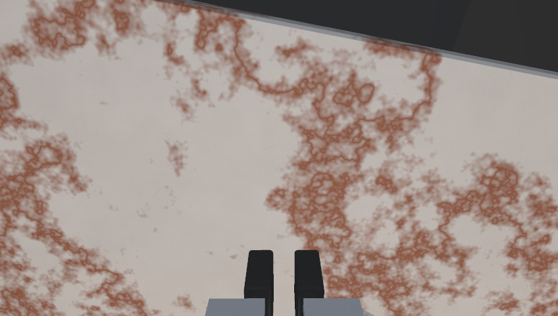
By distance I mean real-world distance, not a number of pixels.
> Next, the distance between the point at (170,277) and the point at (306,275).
about 19.5 cm
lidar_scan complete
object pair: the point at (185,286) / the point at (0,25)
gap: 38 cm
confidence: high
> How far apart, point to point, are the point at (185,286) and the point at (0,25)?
38 cm
